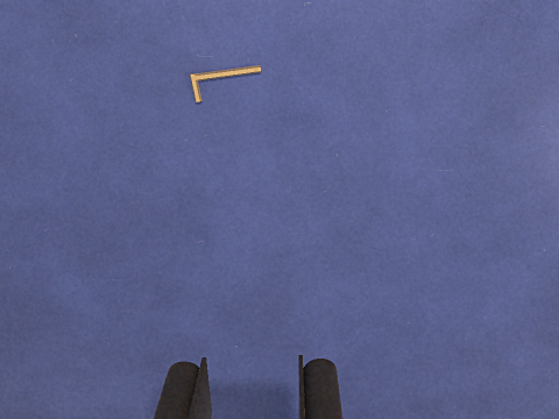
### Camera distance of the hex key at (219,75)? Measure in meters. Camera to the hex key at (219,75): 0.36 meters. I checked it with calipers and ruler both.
0.36 meters.

